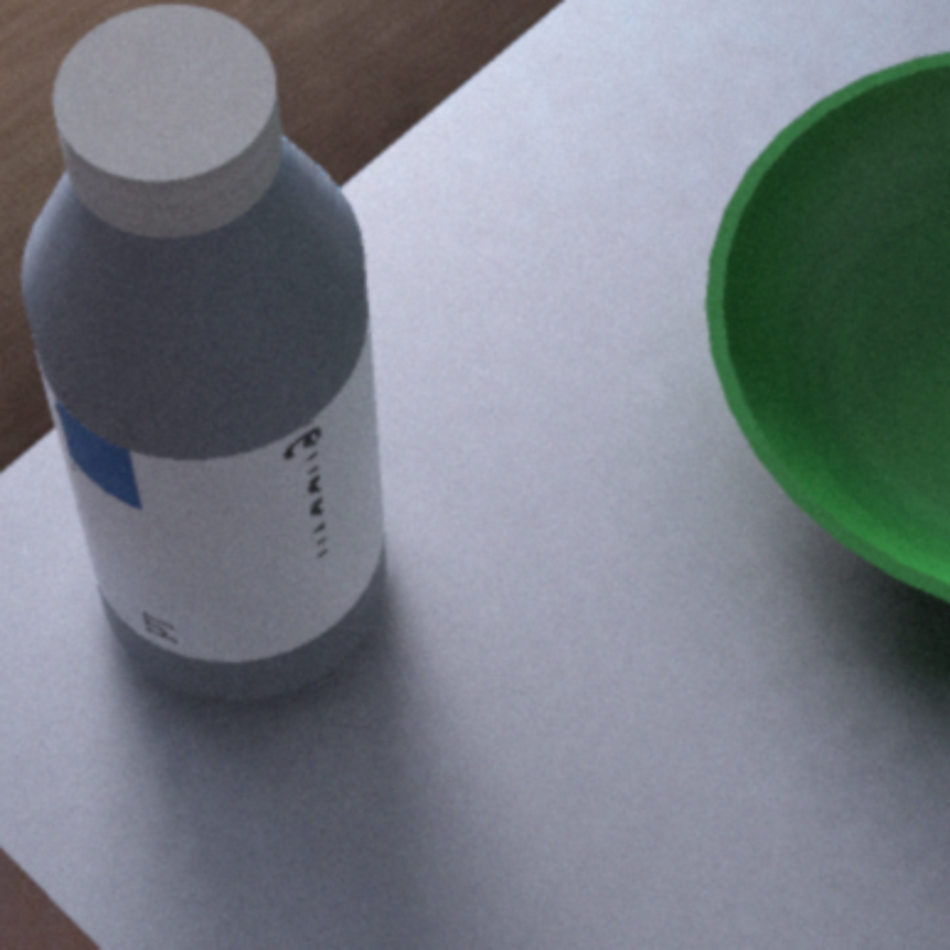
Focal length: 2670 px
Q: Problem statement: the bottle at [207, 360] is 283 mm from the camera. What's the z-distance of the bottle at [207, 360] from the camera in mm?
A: 283
